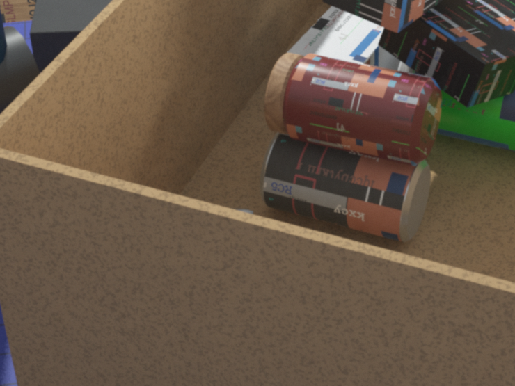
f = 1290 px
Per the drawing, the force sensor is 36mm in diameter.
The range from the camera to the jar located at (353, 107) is 951mm.
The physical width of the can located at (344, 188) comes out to 57mm.
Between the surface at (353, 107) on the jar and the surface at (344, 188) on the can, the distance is 69mm.
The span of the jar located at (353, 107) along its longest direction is 133mm.
